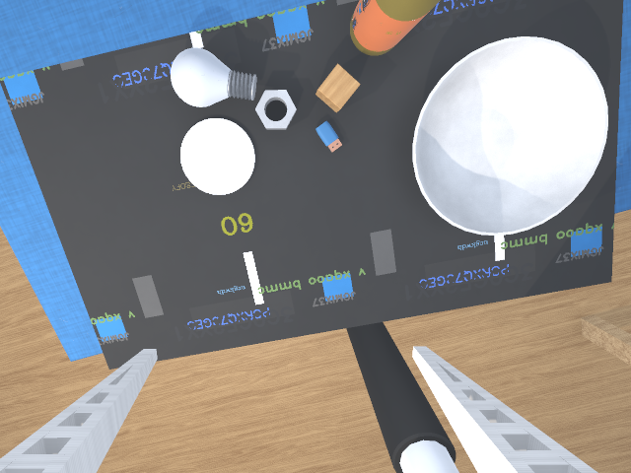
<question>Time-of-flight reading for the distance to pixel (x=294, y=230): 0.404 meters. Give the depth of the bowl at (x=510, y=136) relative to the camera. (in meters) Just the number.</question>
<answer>0.396</answer>
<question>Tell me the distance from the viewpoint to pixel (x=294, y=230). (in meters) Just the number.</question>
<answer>0.404</answer>
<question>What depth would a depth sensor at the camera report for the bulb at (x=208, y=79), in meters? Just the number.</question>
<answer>0.309</answer>
